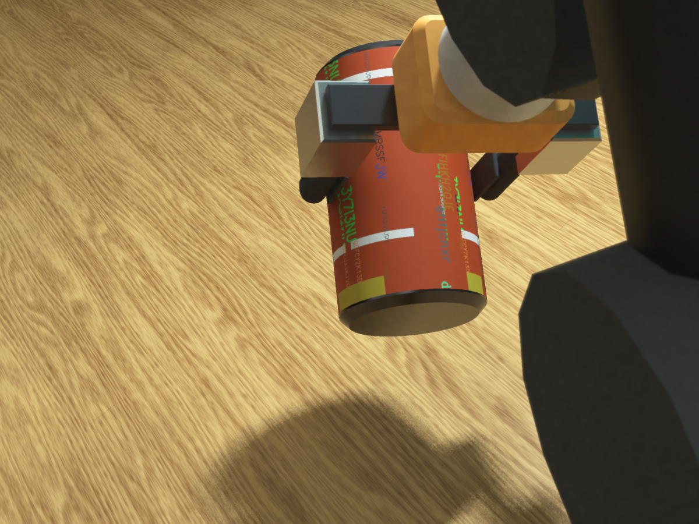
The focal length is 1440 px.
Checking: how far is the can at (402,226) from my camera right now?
61.2 centimeters

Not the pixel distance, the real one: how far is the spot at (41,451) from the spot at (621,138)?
50.4 centimeters

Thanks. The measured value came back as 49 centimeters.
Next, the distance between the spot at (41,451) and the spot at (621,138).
49 centimeters

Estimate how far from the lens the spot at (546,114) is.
51.2 centimeters

